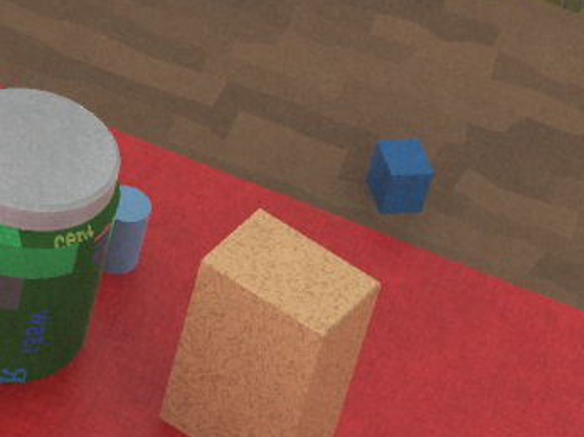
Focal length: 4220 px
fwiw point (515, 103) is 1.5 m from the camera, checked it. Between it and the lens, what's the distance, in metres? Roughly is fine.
1.5 m
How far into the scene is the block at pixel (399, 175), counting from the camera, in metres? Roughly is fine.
around 1.4 m
